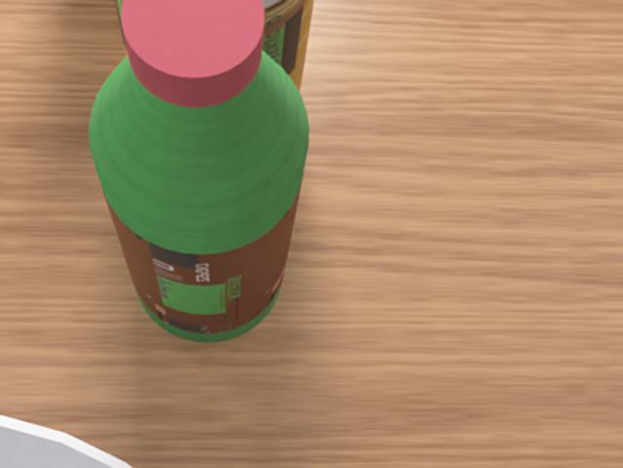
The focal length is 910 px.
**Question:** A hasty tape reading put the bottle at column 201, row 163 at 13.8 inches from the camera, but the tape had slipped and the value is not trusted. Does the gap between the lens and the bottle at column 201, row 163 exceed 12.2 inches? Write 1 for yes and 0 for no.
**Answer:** 0

